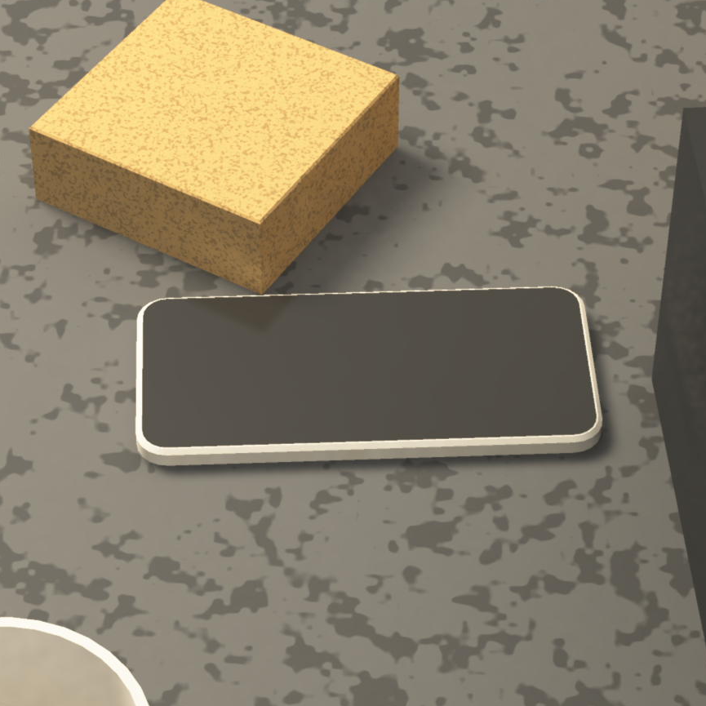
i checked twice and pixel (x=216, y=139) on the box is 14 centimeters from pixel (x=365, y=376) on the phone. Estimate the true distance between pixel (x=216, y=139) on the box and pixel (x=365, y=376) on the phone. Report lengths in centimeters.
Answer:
I get 14 centimeters.
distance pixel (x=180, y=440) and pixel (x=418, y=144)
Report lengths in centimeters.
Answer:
I get 23.2 centimeters.
